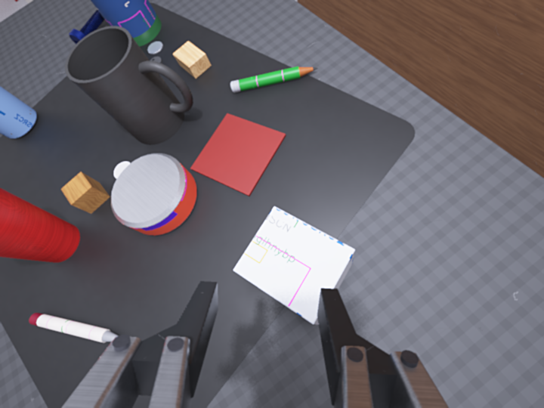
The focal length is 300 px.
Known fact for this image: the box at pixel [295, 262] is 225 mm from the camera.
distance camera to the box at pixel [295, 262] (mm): 225
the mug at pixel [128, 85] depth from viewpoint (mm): 292
